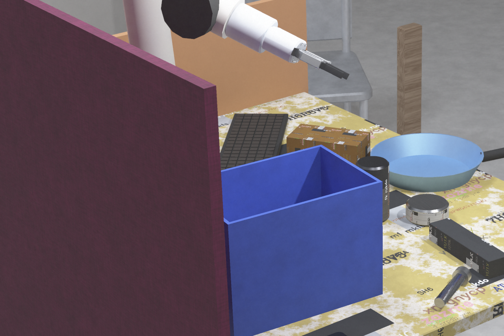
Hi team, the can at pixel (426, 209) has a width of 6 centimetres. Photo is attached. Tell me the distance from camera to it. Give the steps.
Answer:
True span = 6.0 cm, as given
Endpoints: (405, 210), (448, 210)
Span in the image = 448 - 405 = 43 px
Focal length ~ 1310 px
Distance = focal length * true span / span in the image = 1310 * 6.0 / 43 = 182.8 cm
